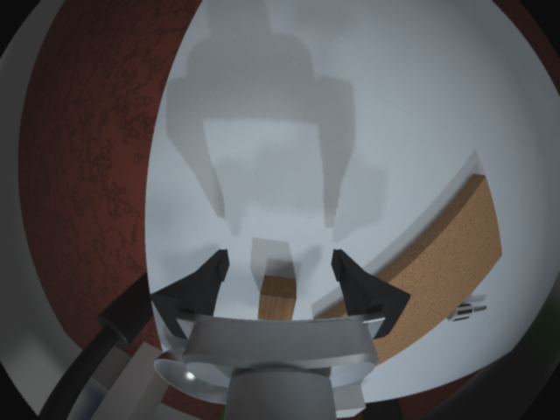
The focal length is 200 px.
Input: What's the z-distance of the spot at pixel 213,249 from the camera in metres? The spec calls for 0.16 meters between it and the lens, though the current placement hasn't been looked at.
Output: 0.188
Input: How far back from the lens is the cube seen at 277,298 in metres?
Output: 0.16
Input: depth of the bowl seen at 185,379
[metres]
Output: 0.223
